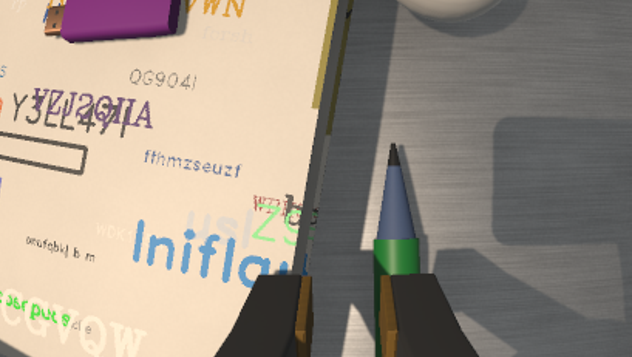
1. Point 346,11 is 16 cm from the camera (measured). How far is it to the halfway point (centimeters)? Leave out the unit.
8
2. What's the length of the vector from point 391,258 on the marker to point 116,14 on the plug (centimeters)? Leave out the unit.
10.1
